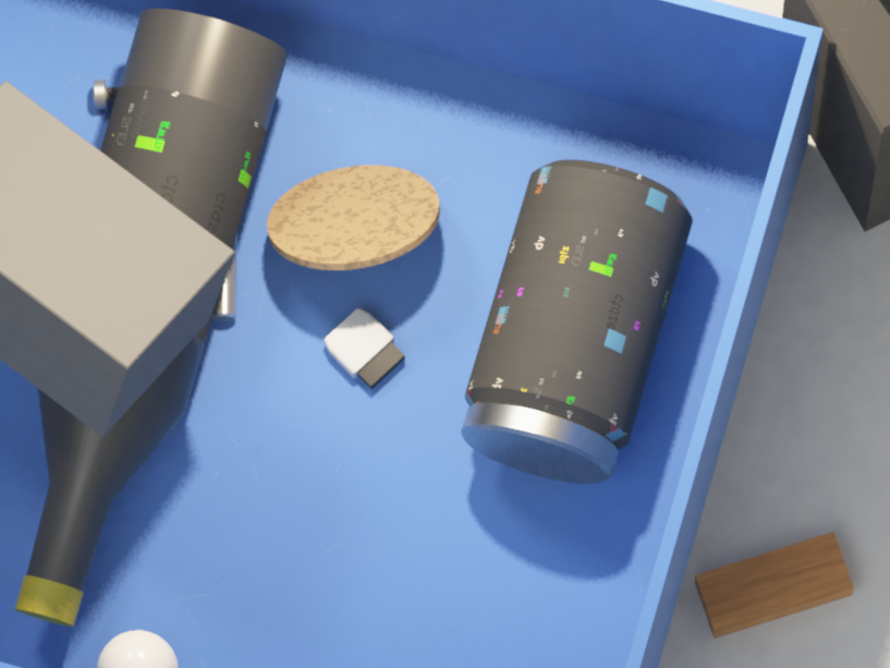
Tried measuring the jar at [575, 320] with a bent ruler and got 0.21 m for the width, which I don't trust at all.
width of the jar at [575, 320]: 0.08 m
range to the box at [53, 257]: 2.29 m
